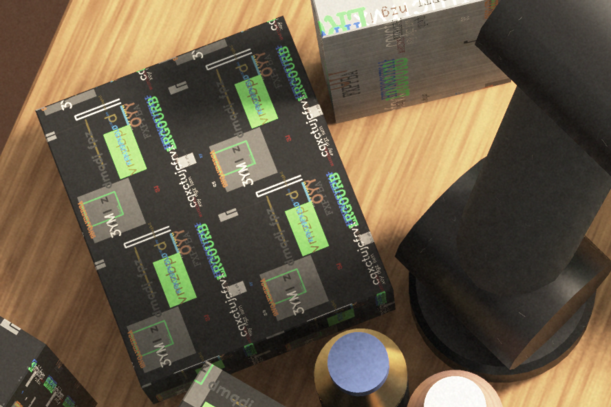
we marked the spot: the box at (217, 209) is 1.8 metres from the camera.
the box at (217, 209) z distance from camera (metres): 1.8
